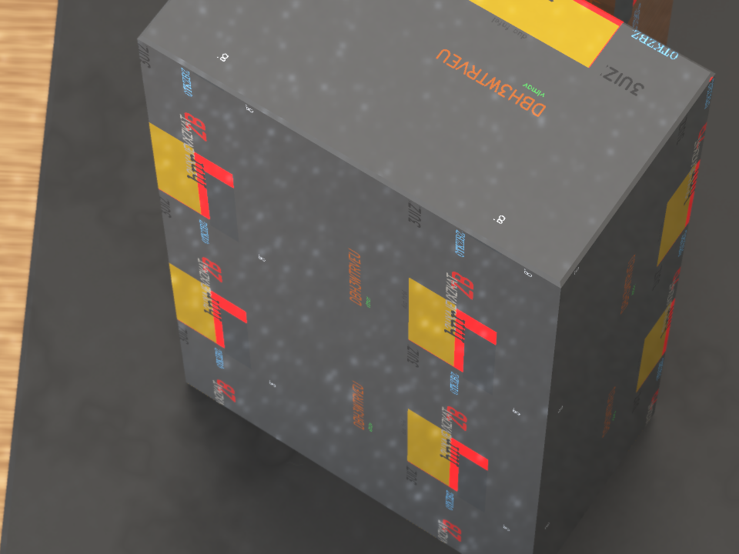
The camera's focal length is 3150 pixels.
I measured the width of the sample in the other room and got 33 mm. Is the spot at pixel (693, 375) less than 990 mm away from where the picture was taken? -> Yes
